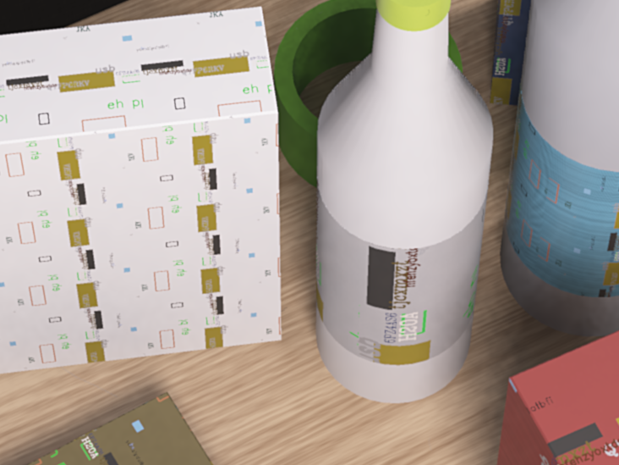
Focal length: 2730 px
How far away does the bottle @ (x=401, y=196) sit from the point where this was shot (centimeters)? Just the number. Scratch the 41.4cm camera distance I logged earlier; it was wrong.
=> 115.9
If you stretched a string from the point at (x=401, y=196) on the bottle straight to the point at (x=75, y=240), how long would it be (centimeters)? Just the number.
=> 16.1
